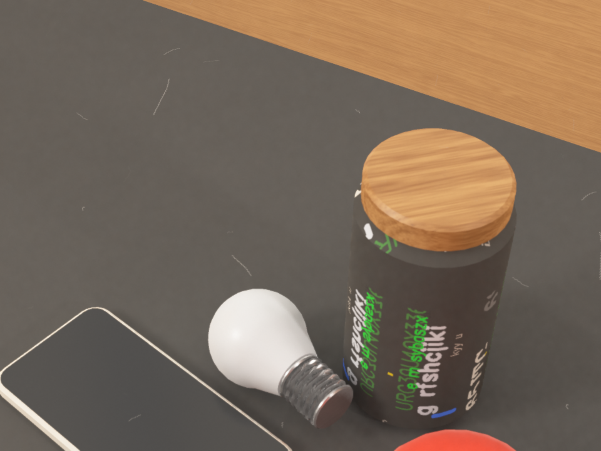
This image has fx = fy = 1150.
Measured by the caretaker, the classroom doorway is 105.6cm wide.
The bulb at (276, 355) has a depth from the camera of 54.4cm.
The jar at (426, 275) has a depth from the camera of 47.9cm.
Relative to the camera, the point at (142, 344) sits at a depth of 58.6cm.
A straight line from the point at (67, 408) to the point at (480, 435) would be 20.3cm long.
